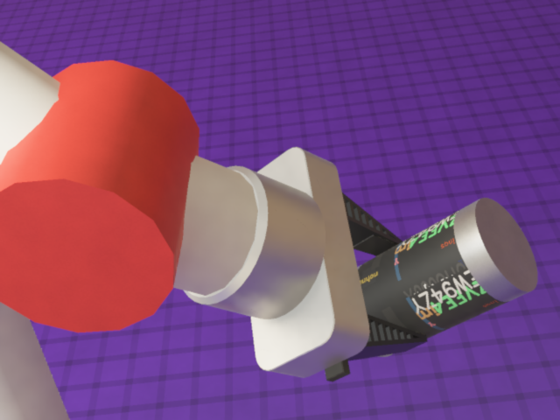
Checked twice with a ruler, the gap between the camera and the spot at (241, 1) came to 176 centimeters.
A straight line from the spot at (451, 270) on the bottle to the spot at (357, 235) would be 7 centimeters long.
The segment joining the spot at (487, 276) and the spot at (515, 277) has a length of 2 centimeters.
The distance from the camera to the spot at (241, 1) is 176 centimeters.
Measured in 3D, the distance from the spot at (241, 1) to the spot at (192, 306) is 94 centimeters.
